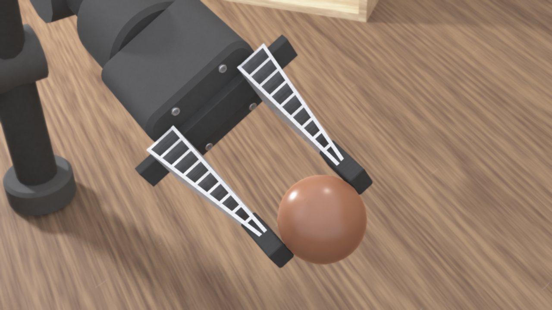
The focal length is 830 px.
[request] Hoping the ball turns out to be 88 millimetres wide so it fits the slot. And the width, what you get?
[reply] about 42 millimetres
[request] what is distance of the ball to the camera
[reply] about 374 millimetres
